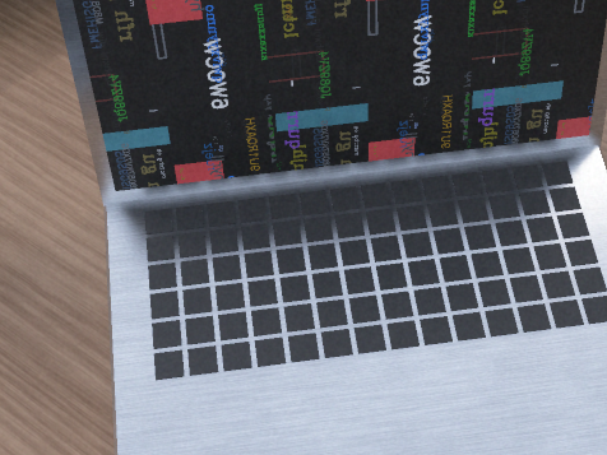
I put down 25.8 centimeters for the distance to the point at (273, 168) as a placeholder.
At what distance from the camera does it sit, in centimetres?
65.5 cm.
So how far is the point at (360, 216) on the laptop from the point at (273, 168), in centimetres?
6 cm.
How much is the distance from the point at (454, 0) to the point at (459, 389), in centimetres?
21.5 cm.
